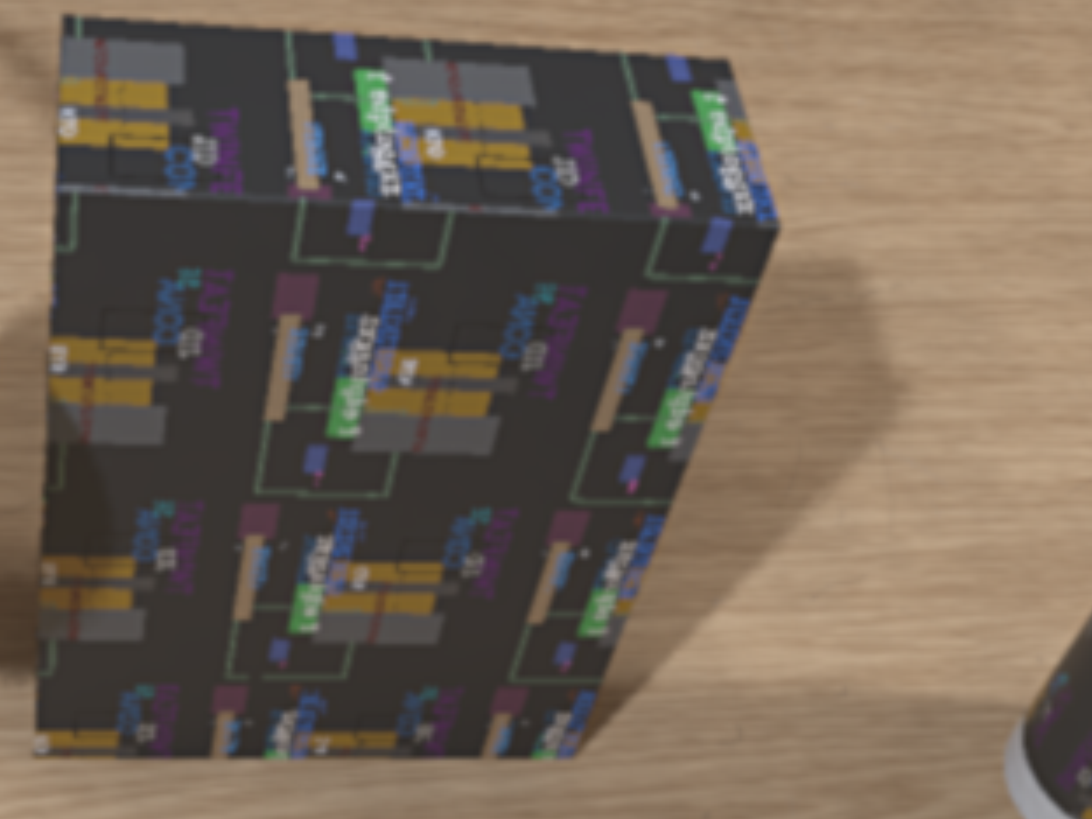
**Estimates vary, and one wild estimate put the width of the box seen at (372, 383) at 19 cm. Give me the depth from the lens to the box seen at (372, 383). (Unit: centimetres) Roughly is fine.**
48 cm

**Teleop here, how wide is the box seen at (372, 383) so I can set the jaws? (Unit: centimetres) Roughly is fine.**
16 cm

